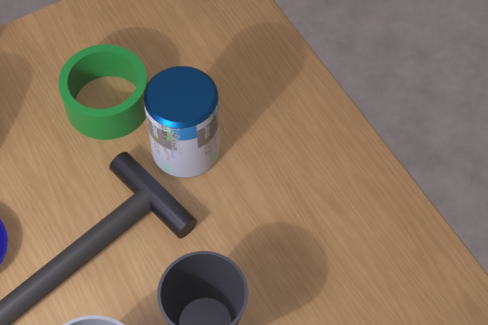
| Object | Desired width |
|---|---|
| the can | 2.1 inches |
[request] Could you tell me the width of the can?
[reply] 2.8 inches
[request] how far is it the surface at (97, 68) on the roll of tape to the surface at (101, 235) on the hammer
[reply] 8.3 inches
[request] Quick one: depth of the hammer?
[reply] 34 inches
